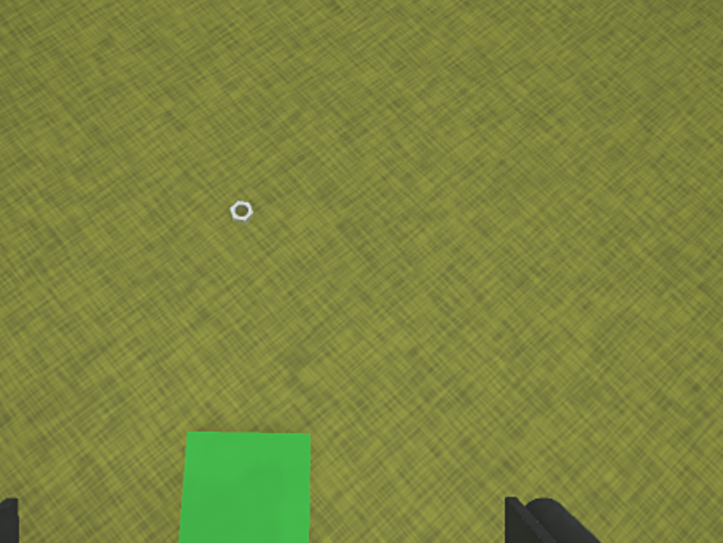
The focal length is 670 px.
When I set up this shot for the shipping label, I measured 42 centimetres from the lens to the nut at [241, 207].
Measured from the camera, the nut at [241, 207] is 42 centimetres away.
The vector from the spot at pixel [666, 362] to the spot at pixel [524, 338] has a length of 8.7 centimetres.
